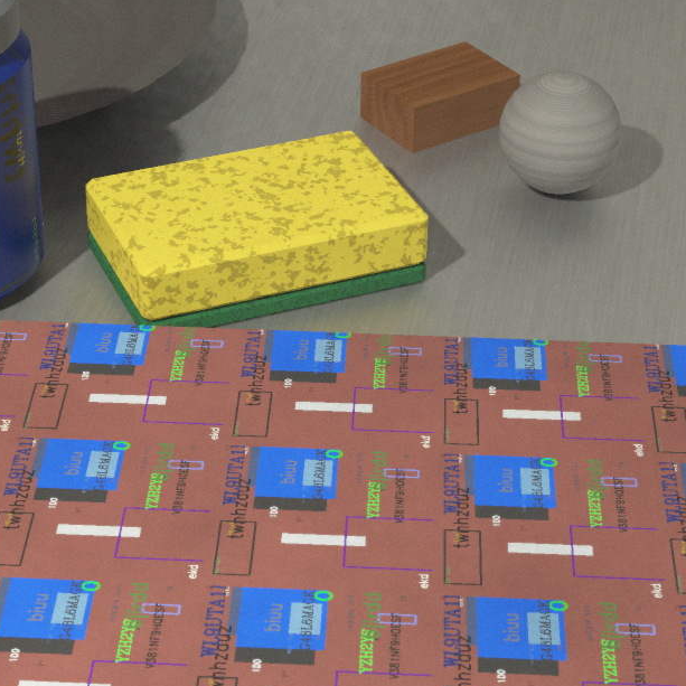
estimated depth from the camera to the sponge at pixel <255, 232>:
0.625m.
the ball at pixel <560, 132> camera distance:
0.669m.
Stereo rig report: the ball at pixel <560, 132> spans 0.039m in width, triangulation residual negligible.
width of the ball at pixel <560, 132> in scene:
0.039m.
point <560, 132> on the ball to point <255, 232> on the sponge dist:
0.11m.
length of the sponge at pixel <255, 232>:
0.099m.
